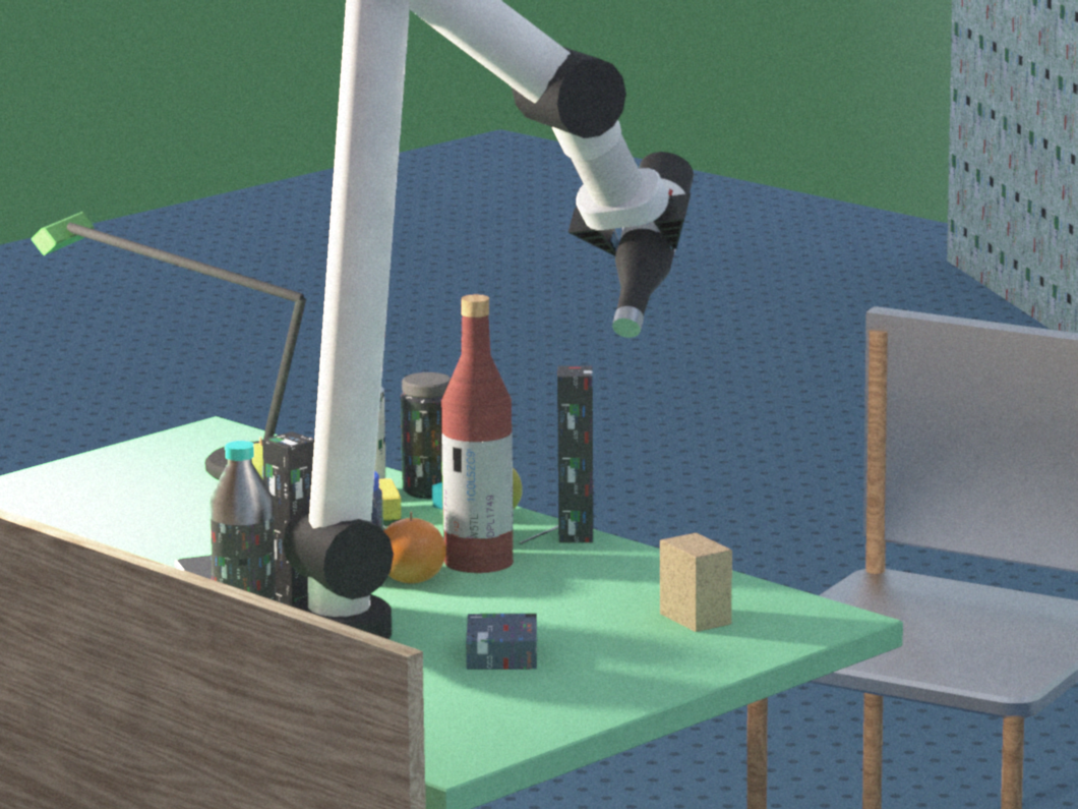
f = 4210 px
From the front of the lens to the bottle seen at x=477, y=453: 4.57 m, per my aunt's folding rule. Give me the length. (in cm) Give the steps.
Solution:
Depth = 457.0 cm (your figure)
Edges: (475, 295), (478, 572)
Size in pixels = √((478 − 475)² + (572 − 295)²) = 277 px
Real size = depth × size in pixels ÷ focal length = 457.0 × 277 ÷ 4210 = 30.1 cm
